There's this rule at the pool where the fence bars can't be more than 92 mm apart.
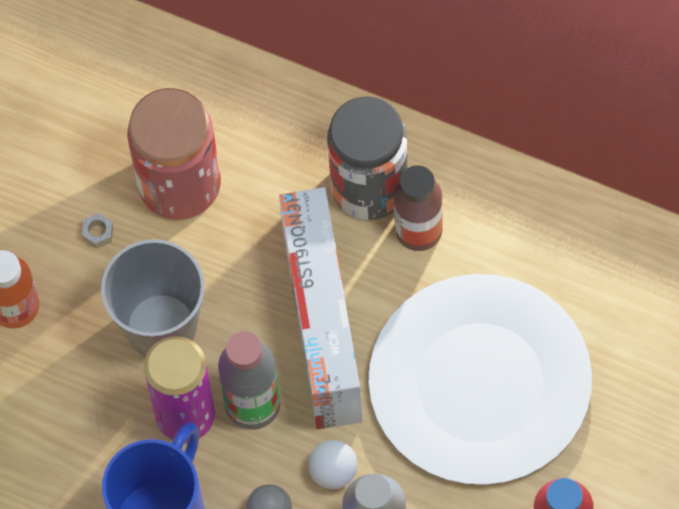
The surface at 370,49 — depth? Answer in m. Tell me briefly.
Approximately 3.72 metres.
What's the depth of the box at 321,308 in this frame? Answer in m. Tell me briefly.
I'd estimate 3.3 metres.
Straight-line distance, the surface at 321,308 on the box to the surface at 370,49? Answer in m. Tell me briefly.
Looks like 0.49 metres.
